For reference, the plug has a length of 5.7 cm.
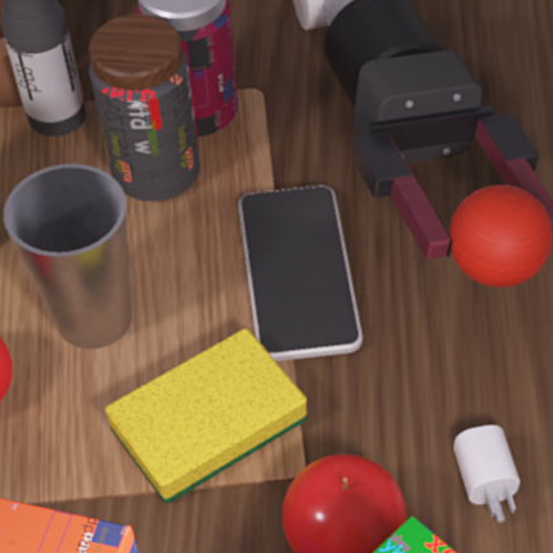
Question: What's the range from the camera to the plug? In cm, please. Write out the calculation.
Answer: Real size = 5.7 cm (your figure)
Endpoints: (474, 429), (504, 520)
Size in the image = √((504 − 474)² + (520 − 429)²) = 96 px
Focal length ≈ 1230 px
Depth = focal length × real size ÷ size in the image = 1230 × 5.7 ÷ 96 = 73.0 cm
